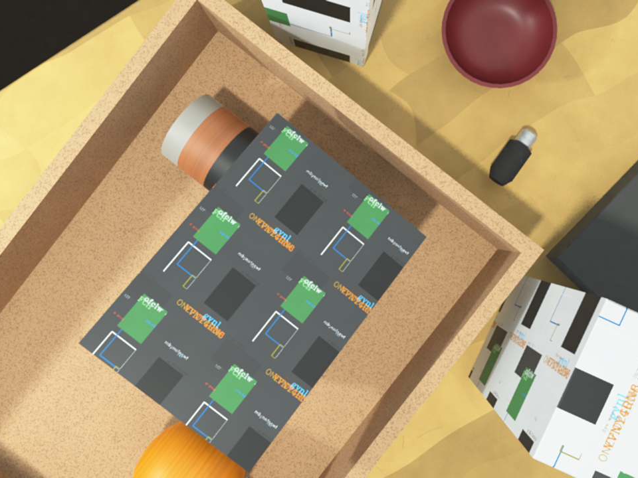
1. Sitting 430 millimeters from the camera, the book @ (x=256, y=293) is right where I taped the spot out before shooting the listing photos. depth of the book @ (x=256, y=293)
That's 430 millimeters.
